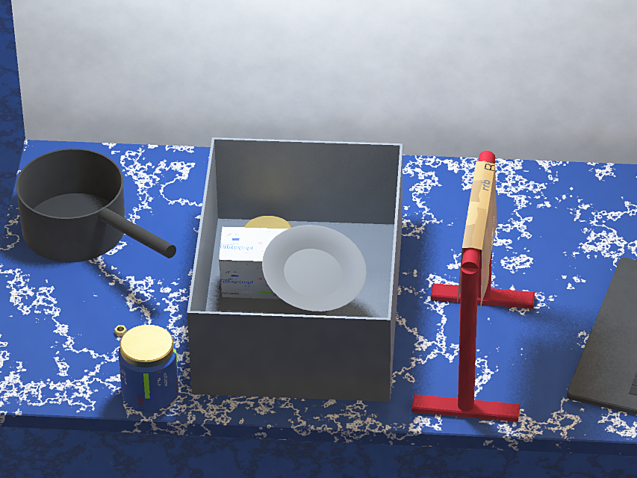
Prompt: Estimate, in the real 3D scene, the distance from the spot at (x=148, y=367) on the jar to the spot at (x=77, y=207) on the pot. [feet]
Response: 1.6 ft

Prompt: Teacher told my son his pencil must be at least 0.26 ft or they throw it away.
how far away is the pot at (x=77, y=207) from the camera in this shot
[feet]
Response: 15.9 ft

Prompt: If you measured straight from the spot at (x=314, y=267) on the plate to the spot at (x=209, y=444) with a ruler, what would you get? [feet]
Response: 3.1 ft

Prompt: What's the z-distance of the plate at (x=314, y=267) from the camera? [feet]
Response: 15.1 ft

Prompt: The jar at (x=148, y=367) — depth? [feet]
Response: 14.6 ft

